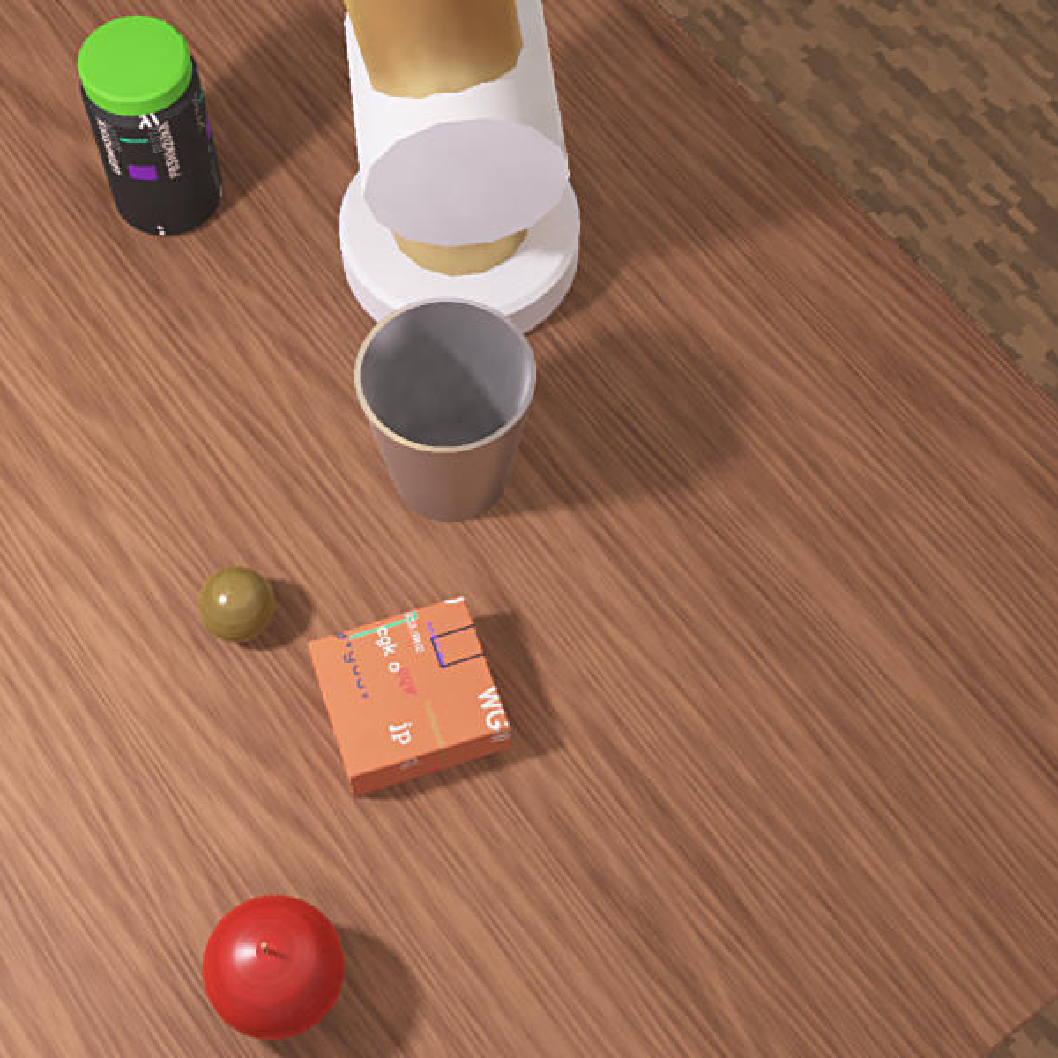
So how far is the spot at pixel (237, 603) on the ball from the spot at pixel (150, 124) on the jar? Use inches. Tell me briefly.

Looks like 10.5 inches.

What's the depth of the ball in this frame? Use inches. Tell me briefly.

That's 37.6 inches.

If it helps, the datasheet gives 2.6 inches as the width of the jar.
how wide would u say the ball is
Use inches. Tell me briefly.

1.6 inches

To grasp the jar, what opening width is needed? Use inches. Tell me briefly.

It's 2.6 inches, as stated.

